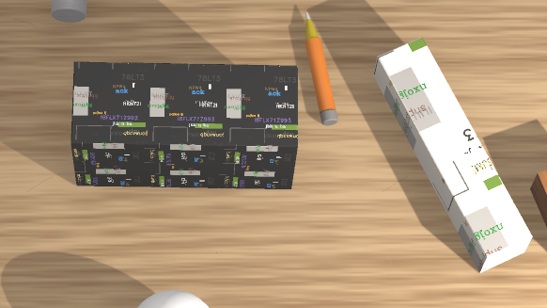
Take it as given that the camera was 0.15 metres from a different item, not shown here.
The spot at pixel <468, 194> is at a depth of 1.62 metres.
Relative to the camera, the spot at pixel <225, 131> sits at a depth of 1.57 metres.
